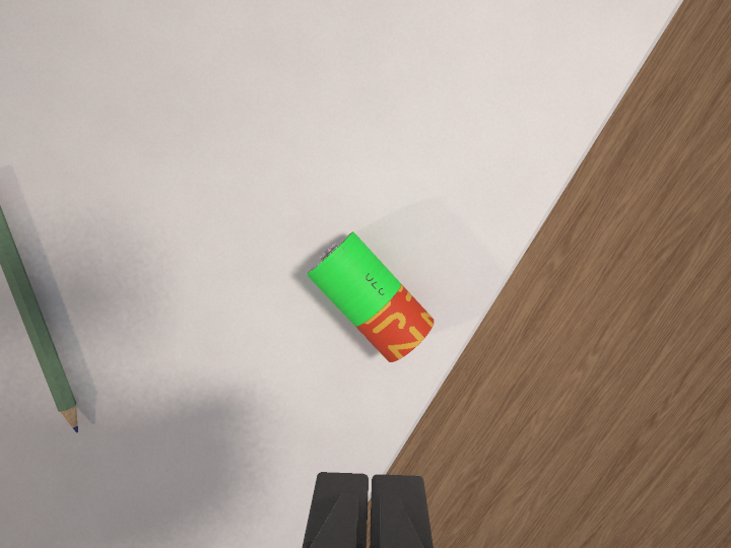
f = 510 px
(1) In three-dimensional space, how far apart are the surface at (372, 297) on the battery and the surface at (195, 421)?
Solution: 115 mm
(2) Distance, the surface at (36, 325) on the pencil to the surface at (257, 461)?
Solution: 120 mm
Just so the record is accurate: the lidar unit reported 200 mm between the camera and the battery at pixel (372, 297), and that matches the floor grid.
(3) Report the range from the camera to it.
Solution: 200 mm
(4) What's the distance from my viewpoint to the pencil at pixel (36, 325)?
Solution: 236 mm
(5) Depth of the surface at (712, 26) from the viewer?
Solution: 917 mm
